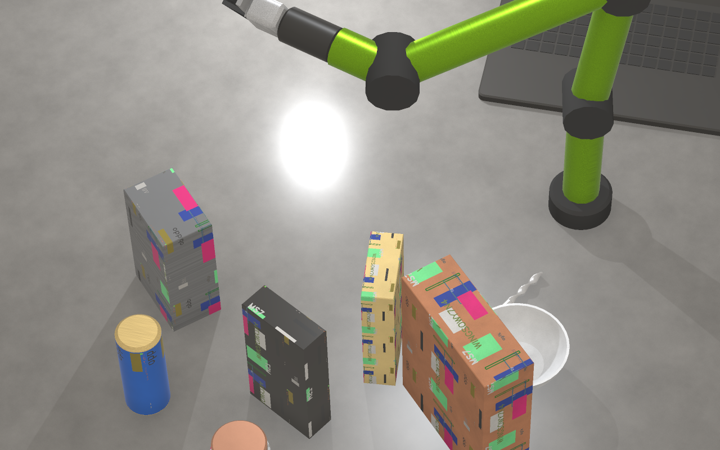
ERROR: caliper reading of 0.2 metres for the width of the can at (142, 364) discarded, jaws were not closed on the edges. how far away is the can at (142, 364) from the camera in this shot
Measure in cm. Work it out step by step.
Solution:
Real size ≈ 5.1 cm
Opposite edges: (120, 368), (165, 361)
Apparent size = √((165 − 120)² + (368 − 361)²) = 46 px
Focal length ≈ 2510 px
Distance = focal length × real size ÷ apparent size = 2510 × 5.1 ÷ 46 = 278.3 cm
